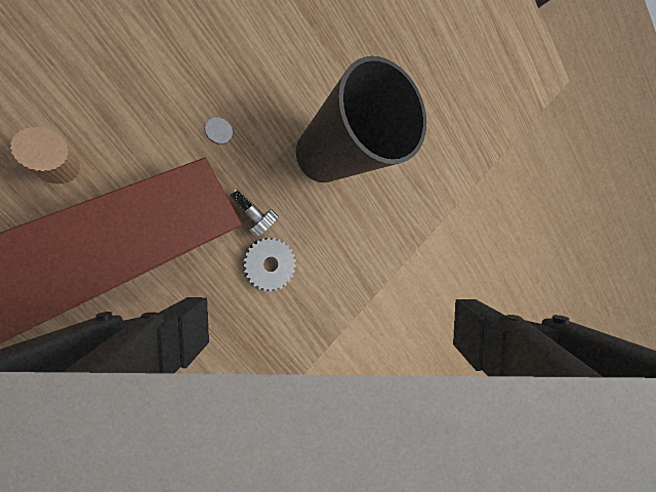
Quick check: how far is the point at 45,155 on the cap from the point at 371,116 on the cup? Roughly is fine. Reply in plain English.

21 cm or so.

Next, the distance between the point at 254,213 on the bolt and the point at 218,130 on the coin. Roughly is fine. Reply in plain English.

Looks like 7 cm.

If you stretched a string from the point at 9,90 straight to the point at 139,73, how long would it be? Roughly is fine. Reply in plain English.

That's roughly 7 cm.

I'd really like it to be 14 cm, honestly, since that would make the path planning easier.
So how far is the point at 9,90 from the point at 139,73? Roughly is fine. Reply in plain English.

About 7 cm apart.

